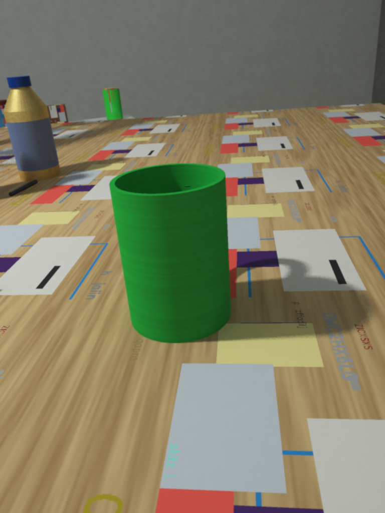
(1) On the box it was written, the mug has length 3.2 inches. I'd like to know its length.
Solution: 3.2 inches.
